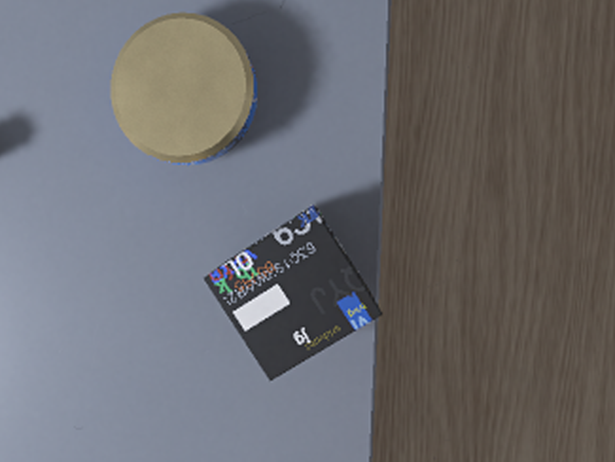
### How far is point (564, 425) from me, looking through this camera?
About 138.8 cm.

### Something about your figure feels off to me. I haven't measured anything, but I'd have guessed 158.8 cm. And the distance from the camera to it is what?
About 138.8 cm.

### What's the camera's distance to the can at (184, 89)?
About 40.6 cm.

